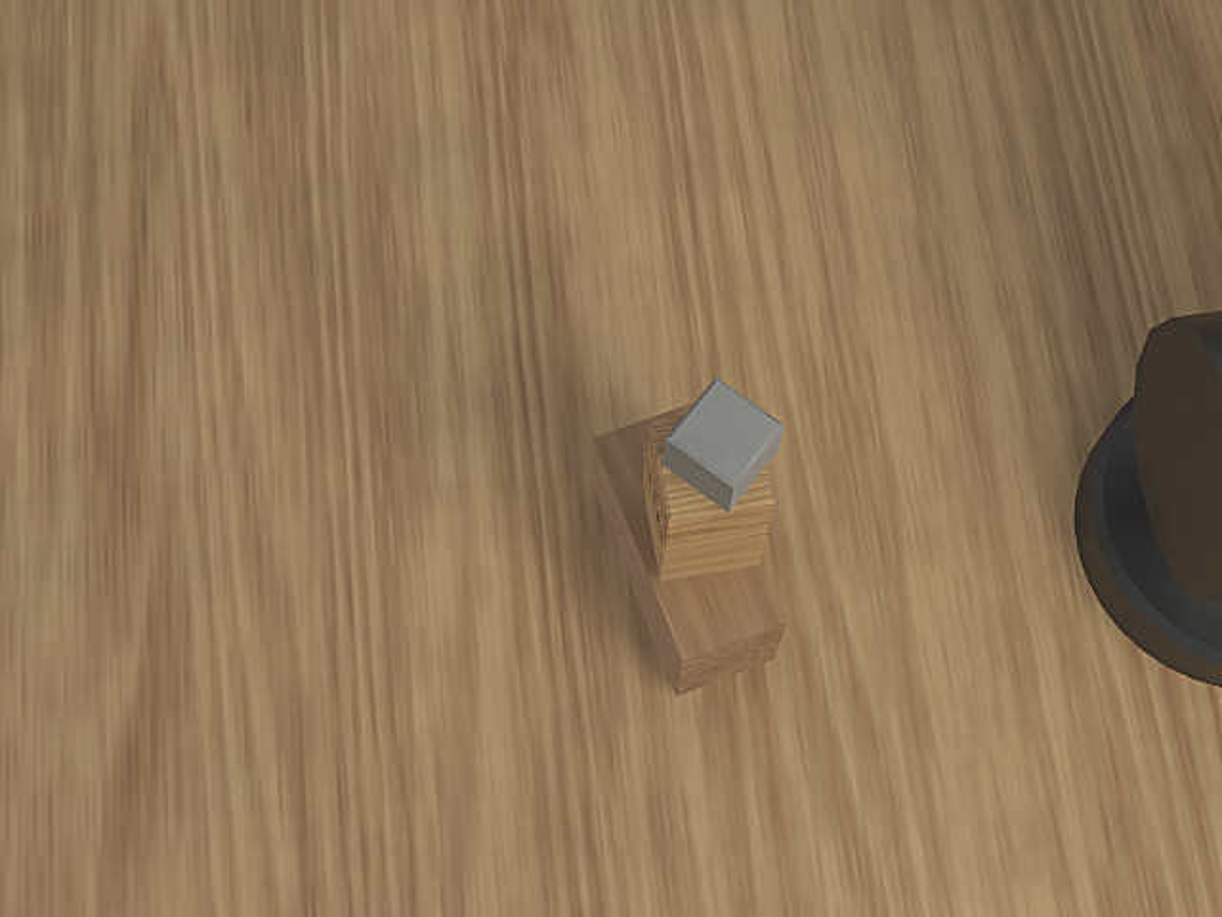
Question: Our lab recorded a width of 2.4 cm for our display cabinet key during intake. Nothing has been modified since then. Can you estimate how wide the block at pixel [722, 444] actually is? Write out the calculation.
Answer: Depth ≈ 58.6 cm
Edges: (685, 416), (759, 472)
Size in pixels = √((759 − 685)² + (472 − 416)²) = 93 px
Focal length ≈ 1810 px
Physical size = depth × size in pixels ÷ focal length = 58.6 × 93 ÷ 1810 = 3.0 cm
